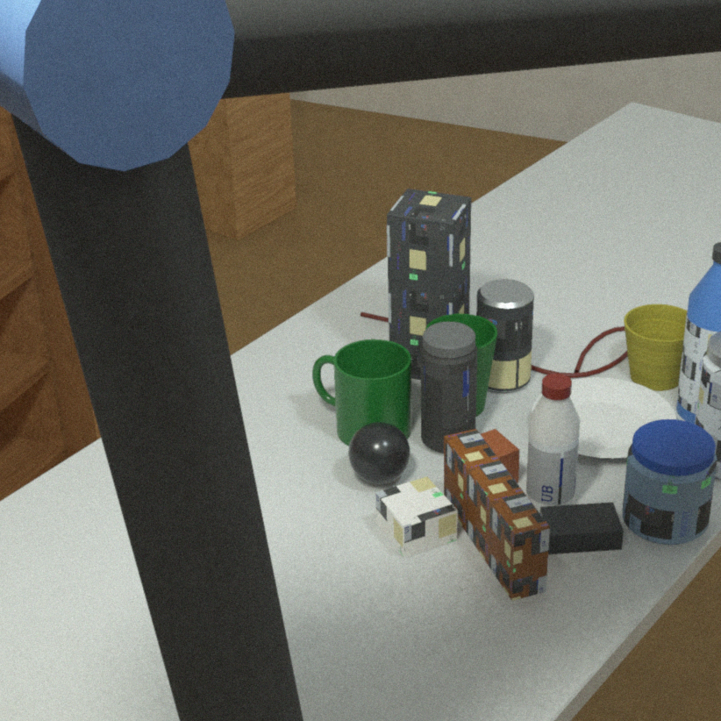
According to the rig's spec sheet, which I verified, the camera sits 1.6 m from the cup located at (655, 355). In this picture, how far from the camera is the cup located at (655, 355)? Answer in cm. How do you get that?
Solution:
Distance ≈ 160.0 cm (your figure)
No estimate is needed, so the answer is 160.0 cm.
